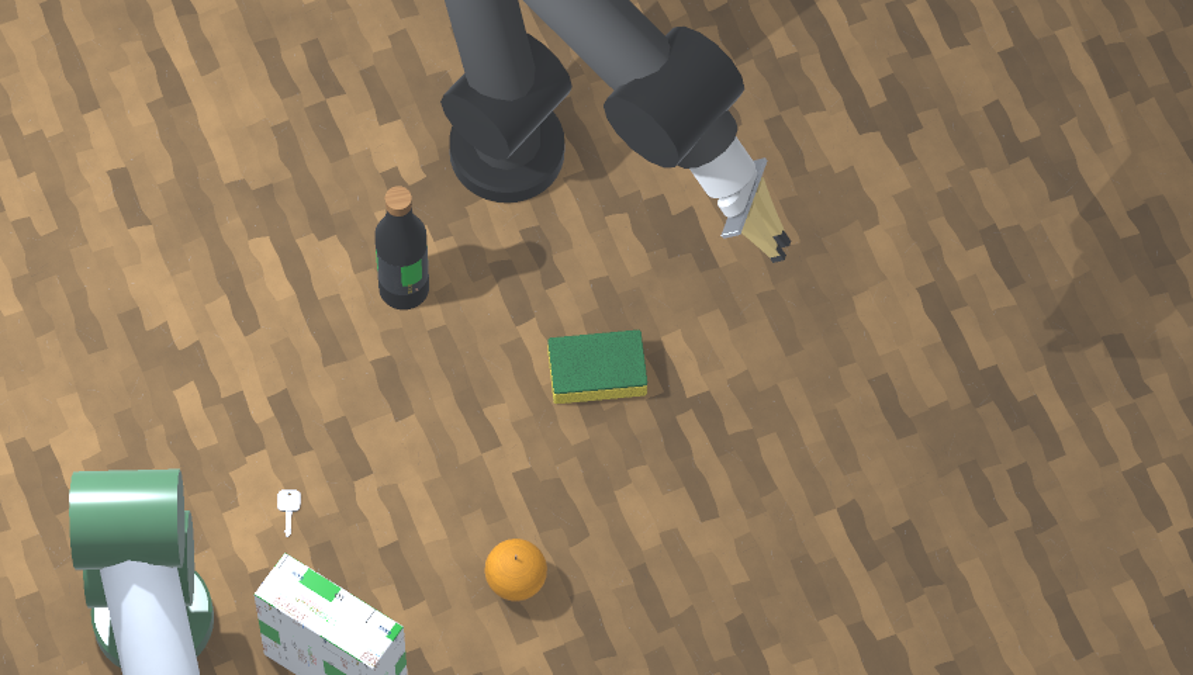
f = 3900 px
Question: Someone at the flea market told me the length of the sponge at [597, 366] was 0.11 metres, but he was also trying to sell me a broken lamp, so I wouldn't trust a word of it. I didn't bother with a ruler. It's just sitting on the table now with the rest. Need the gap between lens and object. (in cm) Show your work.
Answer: Real span ≈ 11.0 cm
Edge pixels: (551, 371), (644, 362)
Apparent span = √((644 − 551)² + (371 − 362)²) = 93 px
Distance = focal length × real span / apparent span = 3900 × 11.0 / 93 = 461.3 cm
